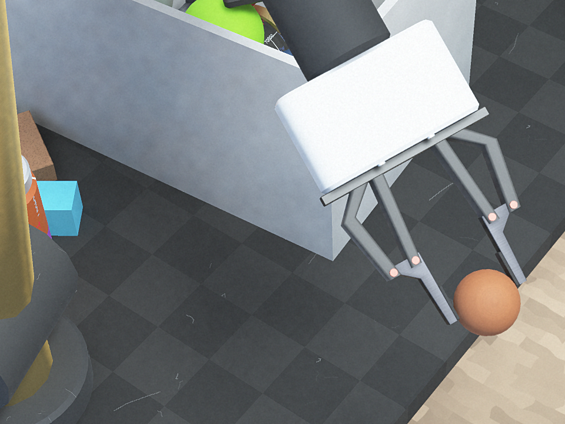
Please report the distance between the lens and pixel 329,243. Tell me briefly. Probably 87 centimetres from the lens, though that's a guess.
Maybe 117.5 centimetres.
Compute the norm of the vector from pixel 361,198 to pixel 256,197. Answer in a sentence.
They're about 40.5 centimetres apart.
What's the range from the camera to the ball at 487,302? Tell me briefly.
Roughly 77.9 centimetres from the viewpoint.
